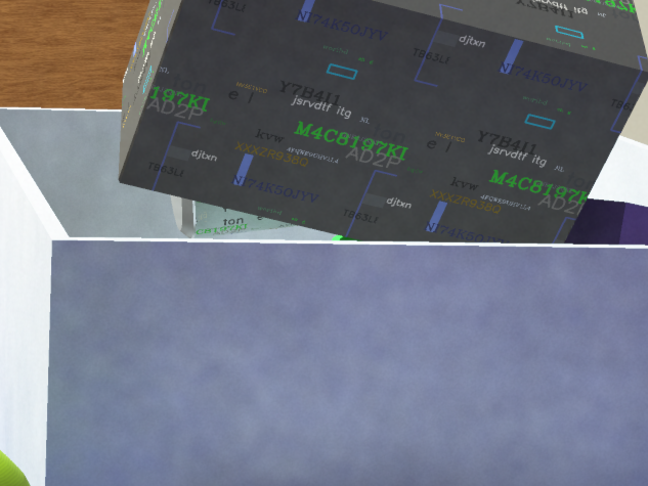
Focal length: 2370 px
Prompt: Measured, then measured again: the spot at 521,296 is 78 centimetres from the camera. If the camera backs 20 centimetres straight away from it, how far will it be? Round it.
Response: 98 centimetres

